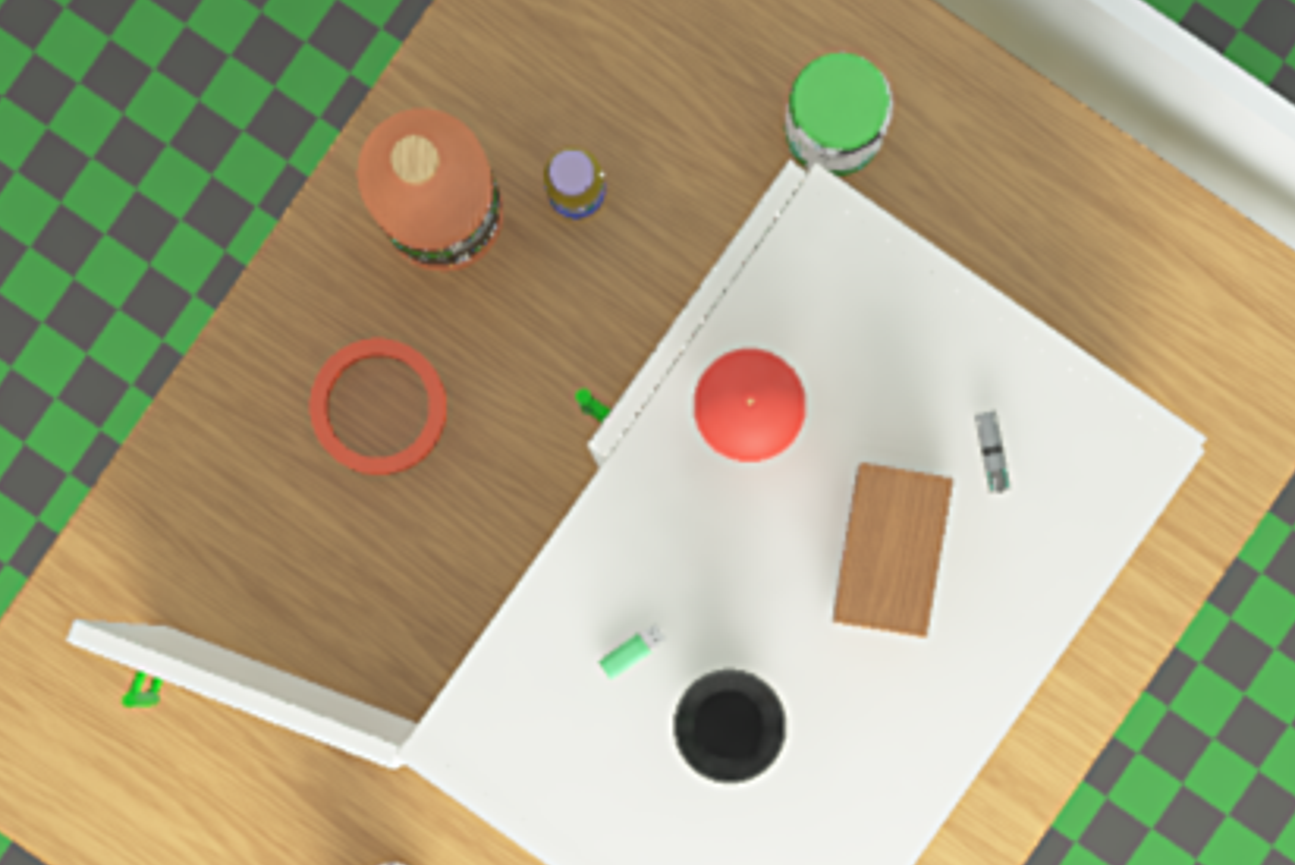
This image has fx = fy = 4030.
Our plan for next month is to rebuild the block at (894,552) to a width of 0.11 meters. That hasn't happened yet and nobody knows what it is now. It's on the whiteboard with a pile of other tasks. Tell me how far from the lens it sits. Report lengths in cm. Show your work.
True span ≈ 5.5 cm
Endpoints: (847, 542), (937, 557)
Span in pixels = √((937 - 847)² + (557 - 542)²) = 91 px
Distance from the camera = focal length × true span / span in pixels = 4030 × 5.5 / 91 = 243.6 cm
